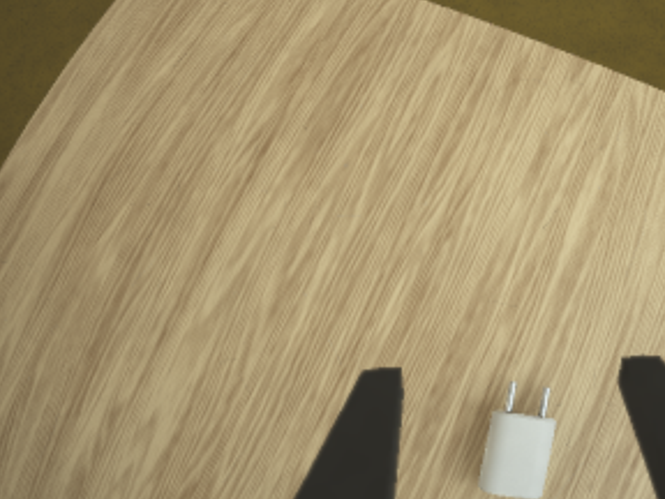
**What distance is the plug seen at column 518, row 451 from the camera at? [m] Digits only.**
0.275

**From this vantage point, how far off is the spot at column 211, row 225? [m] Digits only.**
0.363

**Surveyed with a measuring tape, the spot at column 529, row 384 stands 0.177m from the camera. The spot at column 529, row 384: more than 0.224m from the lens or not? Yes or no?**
No.

